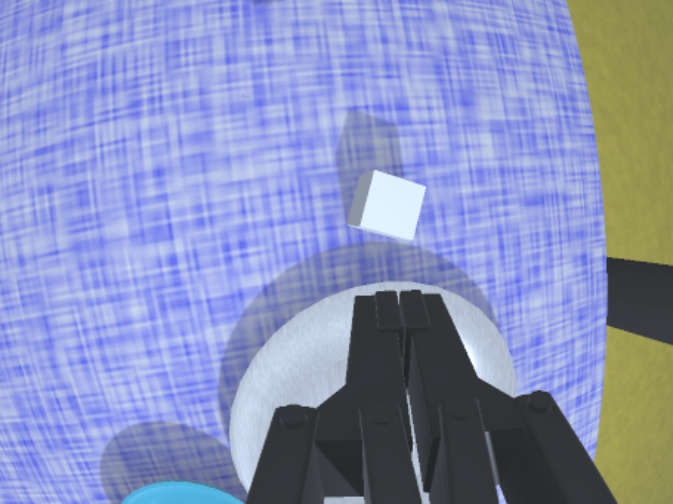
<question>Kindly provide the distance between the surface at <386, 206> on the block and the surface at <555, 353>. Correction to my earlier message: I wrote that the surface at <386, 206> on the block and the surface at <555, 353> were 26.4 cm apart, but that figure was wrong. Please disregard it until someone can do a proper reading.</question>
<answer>about 18.4 cm</answer>
